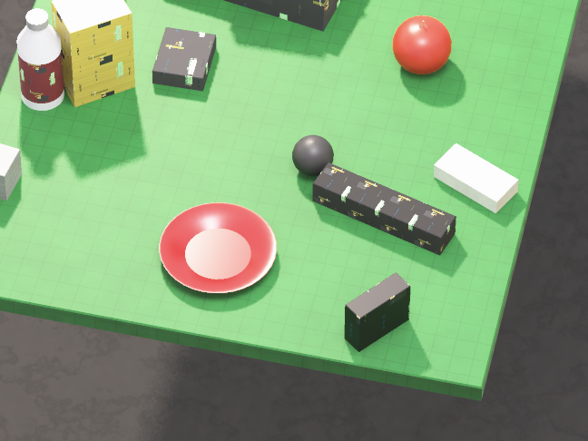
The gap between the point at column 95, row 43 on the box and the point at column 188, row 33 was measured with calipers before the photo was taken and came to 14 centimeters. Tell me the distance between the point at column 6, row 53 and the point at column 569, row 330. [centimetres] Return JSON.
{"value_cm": 88}
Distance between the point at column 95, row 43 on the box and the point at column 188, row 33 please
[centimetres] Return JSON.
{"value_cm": 14}
